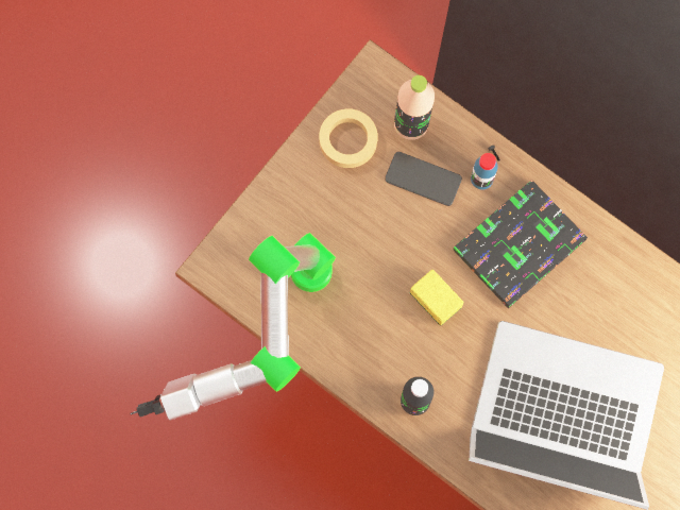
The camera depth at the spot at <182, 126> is 4.44 m.
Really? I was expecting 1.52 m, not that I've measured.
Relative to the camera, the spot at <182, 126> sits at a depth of 4.44 m.
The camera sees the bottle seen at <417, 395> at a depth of 3.18 m.
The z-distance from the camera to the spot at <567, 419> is 3.28 m.
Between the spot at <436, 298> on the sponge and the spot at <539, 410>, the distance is 0.29 m.
